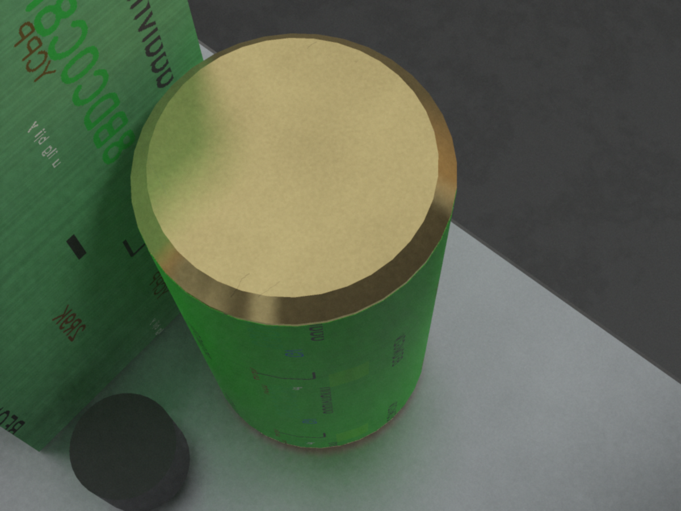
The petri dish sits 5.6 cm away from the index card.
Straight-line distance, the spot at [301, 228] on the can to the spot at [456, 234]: 14 cm.
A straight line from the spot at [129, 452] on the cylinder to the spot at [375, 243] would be 12.1 cm long.
